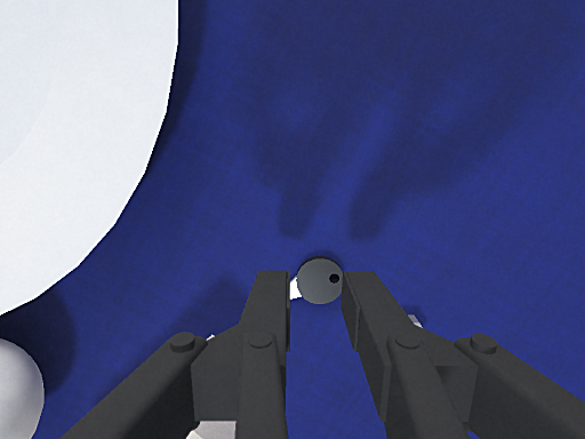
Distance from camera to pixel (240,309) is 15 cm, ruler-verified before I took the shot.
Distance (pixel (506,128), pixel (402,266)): 6.9 cm
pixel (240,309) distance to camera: 15 cm
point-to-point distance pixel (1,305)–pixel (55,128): 7.1 cm
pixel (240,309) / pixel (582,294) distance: 15.1 cm
